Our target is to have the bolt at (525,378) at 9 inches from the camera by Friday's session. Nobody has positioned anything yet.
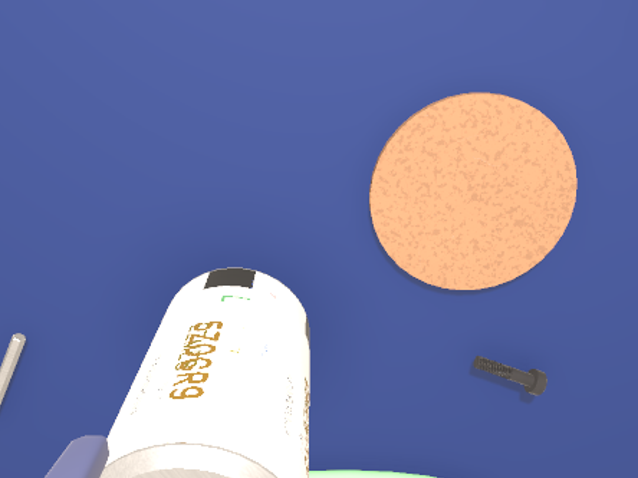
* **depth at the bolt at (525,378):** 11 inches
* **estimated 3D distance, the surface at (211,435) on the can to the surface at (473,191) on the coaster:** 6 inches
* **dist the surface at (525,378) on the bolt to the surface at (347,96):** 6 inches
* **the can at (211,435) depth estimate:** 7 inches
